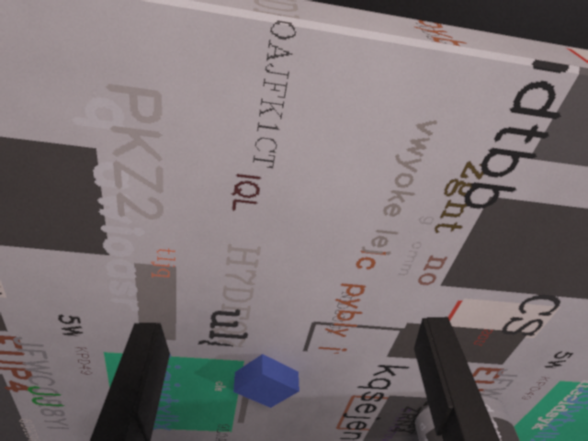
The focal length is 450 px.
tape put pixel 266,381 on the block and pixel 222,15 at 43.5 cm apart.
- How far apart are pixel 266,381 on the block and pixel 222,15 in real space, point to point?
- 43.5 cm
